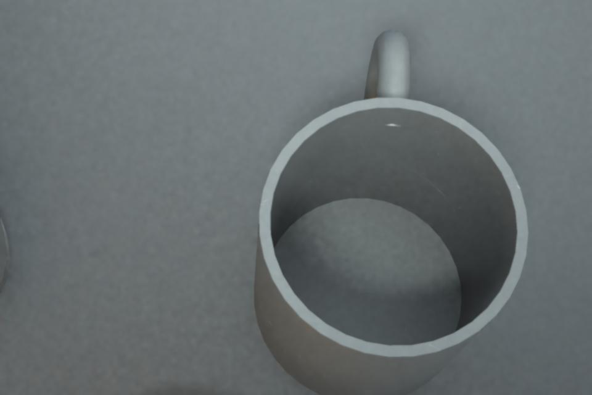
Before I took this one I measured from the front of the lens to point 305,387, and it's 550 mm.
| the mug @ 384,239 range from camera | 568 mm |
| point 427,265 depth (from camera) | 565 mm |
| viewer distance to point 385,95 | 482 mm |
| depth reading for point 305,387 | 550 mm |
